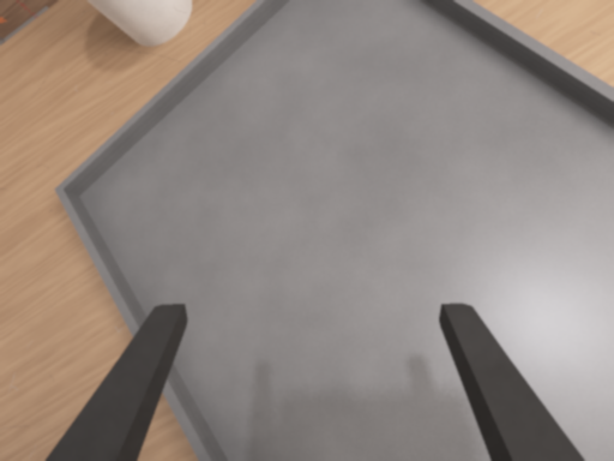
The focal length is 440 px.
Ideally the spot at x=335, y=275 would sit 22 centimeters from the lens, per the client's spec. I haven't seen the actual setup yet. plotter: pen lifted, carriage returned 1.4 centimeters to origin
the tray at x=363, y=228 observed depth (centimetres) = 19
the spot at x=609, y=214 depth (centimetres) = 16
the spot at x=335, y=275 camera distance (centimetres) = 19
